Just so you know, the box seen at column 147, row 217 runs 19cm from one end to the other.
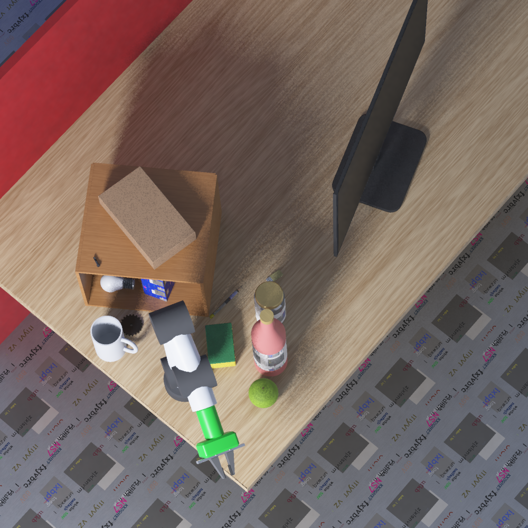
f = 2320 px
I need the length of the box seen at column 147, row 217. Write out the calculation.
Real span ≈ 19.0 cm (given)
No estimate is needed, so the answer is 19.0 cm.
